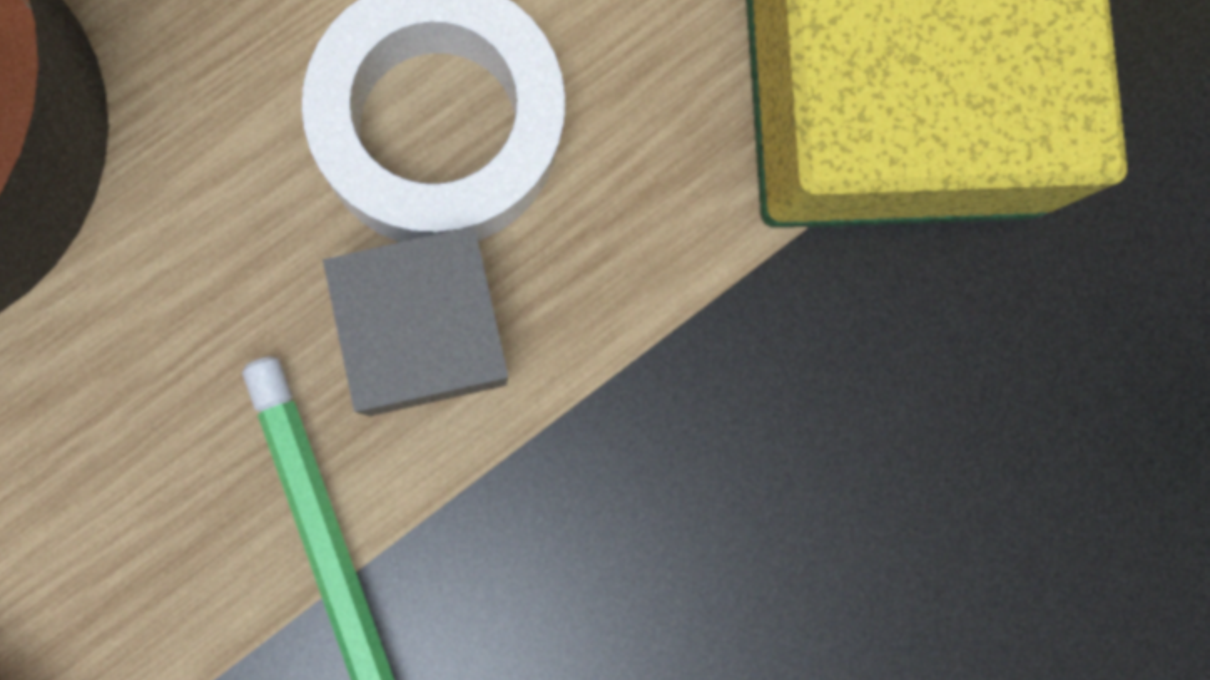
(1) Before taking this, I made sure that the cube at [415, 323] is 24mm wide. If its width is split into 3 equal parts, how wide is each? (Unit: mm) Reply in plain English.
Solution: That would be 8mm.
